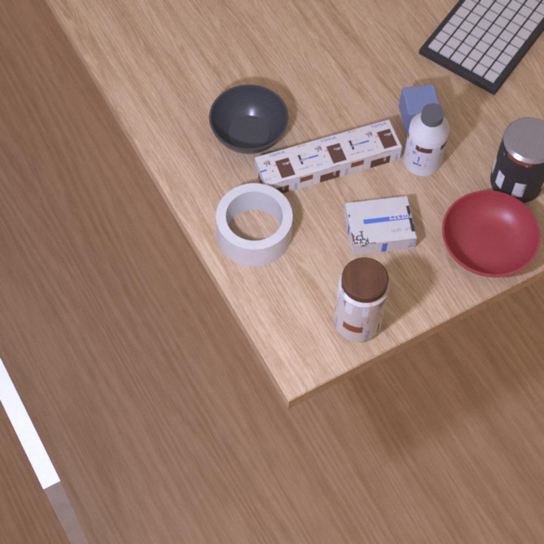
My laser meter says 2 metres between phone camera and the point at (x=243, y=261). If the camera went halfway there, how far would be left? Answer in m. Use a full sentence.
It works out to 1 metre.
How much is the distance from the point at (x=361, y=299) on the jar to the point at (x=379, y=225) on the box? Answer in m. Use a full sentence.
The Euclidean distance from the point at (x=361, y=299) on the jar to the point at (x=379, y=225) on the box measures 0.23 metres.
